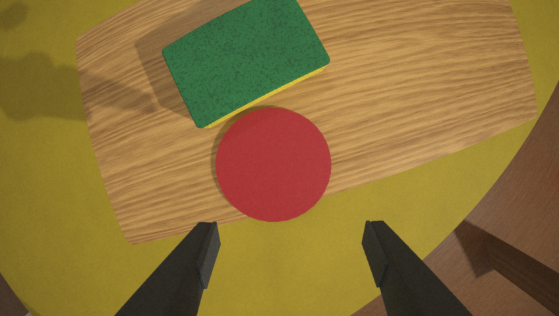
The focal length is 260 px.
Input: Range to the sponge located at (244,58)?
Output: roughly 18cm
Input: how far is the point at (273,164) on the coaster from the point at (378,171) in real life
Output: roughly 10cm
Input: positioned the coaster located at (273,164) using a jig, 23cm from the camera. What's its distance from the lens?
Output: 23cm
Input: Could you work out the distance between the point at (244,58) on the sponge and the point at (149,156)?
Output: roughly 13cm
